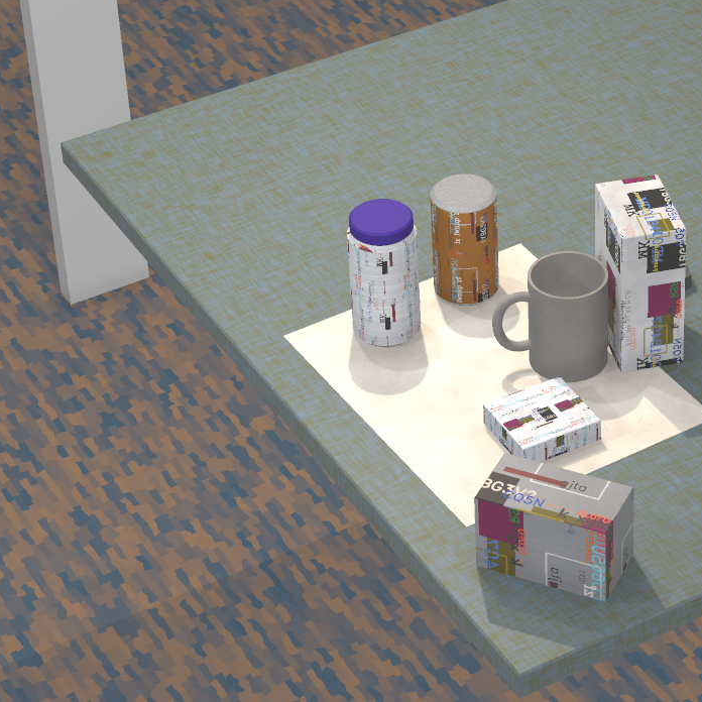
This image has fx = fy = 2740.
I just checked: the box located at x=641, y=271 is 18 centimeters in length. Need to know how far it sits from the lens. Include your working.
Actual span ≈ 18.0 cm (your figure)
Edges: (631, 179), (658, 365)
Apparent span = sqrt((658 - 631)^2 + (365 - 179)^2) = 188 px
Depth = focal length * actual span / apparent span = 2740 * 18.0 / 188 = 262.3 cm
